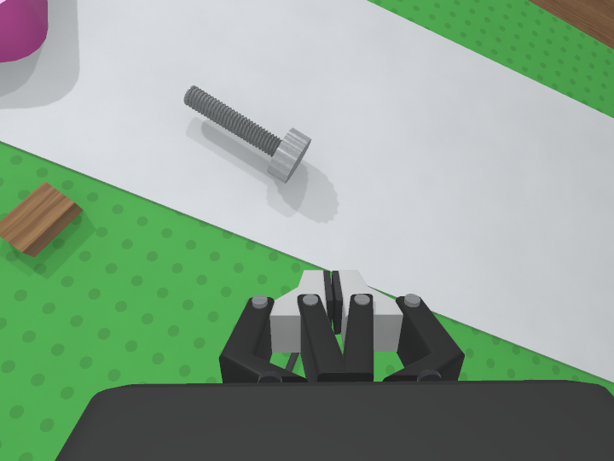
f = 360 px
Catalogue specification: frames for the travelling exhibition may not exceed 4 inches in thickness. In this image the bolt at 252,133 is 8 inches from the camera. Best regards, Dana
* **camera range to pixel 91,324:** 7 inches.
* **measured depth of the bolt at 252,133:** 8 inches.
